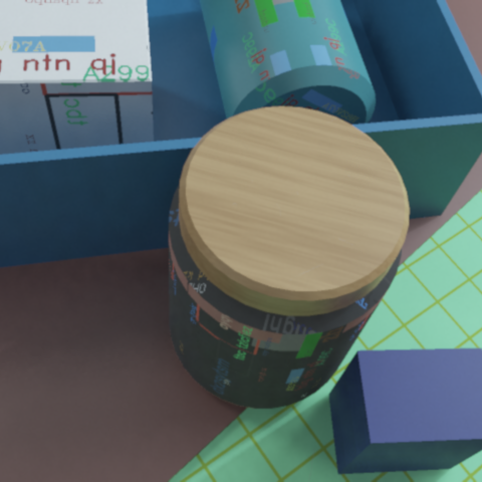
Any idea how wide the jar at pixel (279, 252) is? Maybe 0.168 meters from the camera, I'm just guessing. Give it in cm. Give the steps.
Distance ≈ 21.9 cm
Edge pixels: (168, 231), (389, 286)
Span in pixels = √((389 − 168)² + (286 − 231)²) = 228 px
Focal length ≈ 670 px
True span = distance × span in pixels ÷ focal length = 21.9 × 228 ÷ 670 = 7.5 cm
